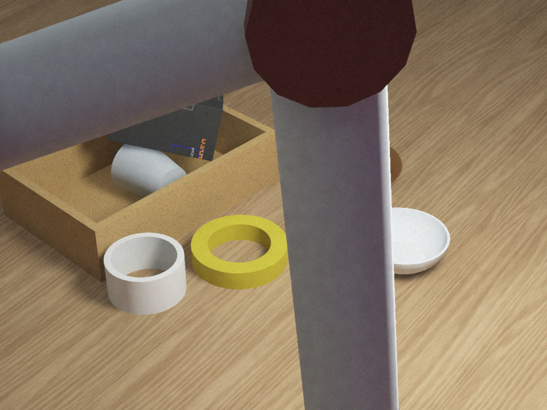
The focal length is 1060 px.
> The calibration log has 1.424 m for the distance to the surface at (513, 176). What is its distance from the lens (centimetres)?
142.4 centimeters
